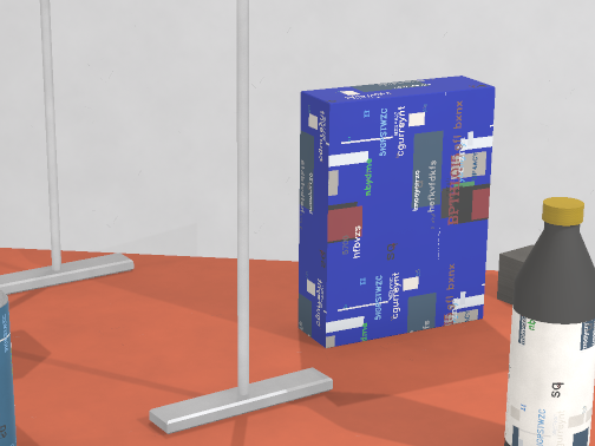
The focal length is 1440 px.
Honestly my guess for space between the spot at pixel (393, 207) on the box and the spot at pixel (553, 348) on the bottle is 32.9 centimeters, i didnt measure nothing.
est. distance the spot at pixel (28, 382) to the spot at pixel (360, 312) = 30.5 centimeters
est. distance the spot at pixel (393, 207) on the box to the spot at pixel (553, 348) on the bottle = 29.4 centimeters
